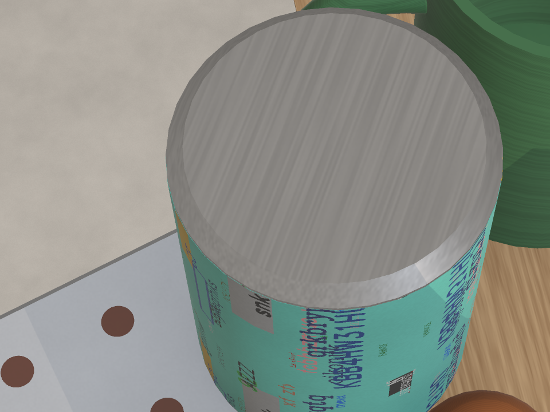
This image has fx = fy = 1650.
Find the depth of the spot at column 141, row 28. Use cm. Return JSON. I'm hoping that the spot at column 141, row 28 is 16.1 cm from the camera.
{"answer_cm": 138.3}
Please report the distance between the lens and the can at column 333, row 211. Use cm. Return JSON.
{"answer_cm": 35.1}
